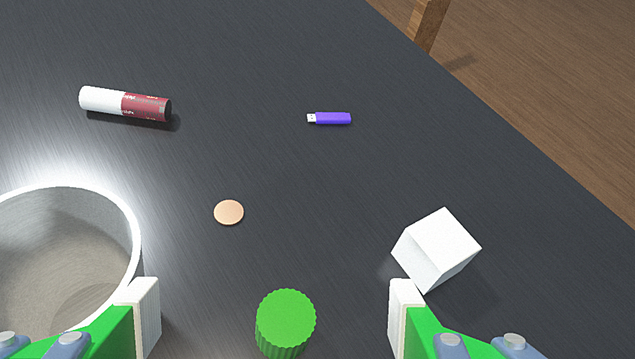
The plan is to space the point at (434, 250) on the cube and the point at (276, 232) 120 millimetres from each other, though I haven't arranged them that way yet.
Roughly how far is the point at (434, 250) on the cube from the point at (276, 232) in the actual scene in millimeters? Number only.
106
